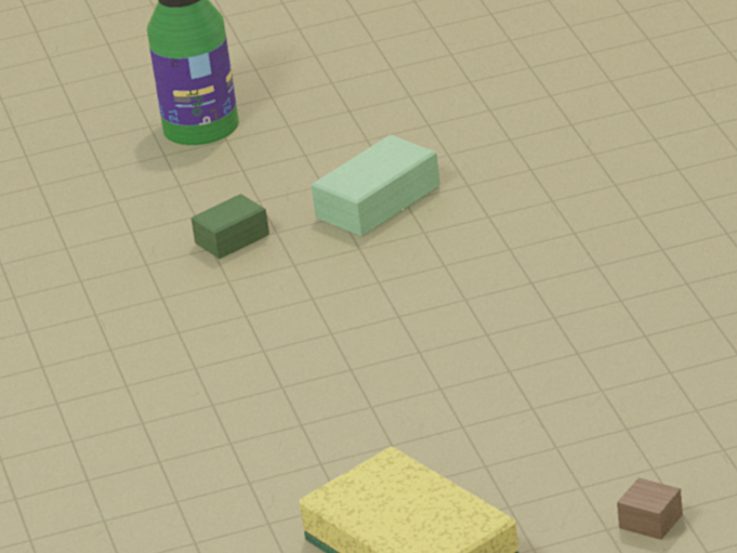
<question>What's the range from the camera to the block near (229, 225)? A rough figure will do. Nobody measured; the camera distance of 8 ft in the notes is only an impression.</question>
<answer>7 ft</answer>
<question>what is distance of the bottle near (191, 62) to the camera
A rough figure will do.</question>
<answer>7 ft</answer>
